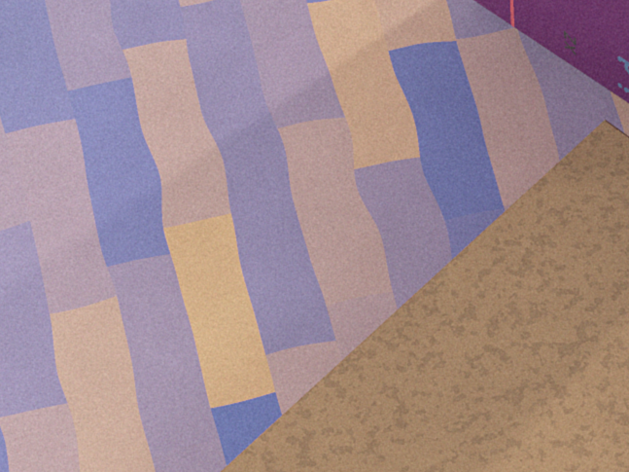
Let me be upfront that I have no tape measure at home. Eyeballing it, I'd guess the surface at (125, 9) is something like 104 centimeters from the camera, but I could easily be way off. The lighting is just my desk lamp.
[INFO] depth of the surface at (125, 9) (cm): 78
